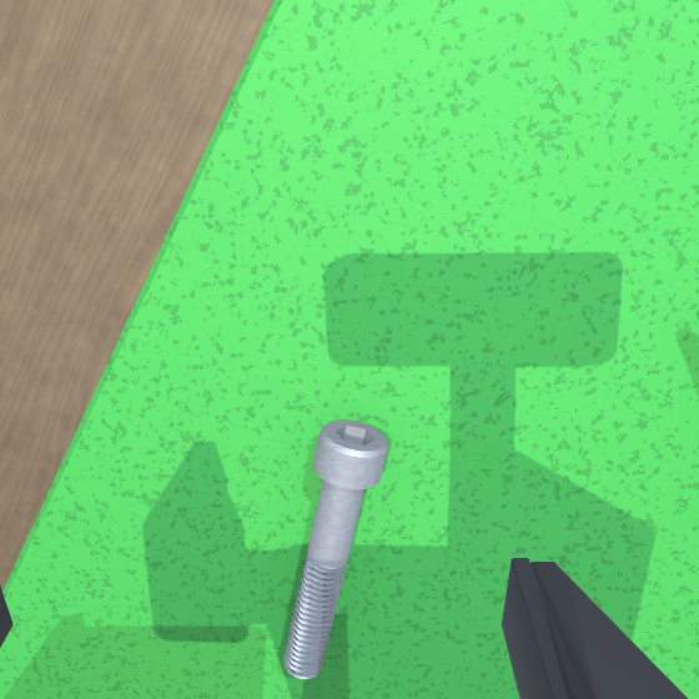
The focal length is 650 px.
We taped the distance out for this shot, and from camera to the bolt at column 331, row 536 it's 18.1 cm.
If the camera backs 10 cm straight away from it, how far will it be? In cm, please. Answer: 28.1
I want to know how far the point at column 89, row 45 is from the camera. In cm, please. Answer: 91.1
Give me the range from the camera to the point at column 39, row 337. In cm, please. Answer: 106.2
